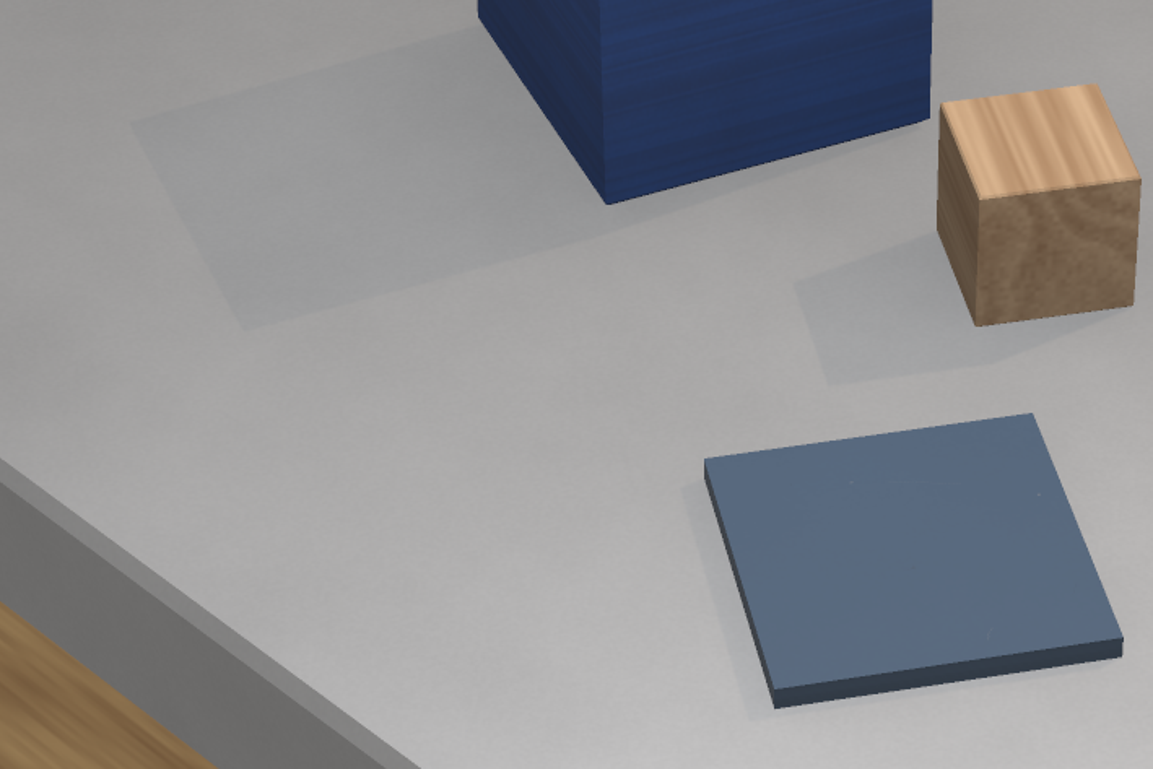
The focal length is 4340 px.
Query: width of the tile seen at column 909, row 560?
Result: About 49 mm across.
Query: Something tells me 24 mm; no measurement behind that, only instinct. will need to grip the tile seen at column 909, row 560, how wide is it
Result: Somewhere near 49 mm.
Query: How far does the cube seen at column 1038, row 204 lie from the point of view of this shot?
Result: It's roughly 635 mm from the lens.
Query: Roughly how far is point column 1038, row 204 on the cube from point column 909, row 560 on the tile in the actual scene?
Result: It's about 63 mm.
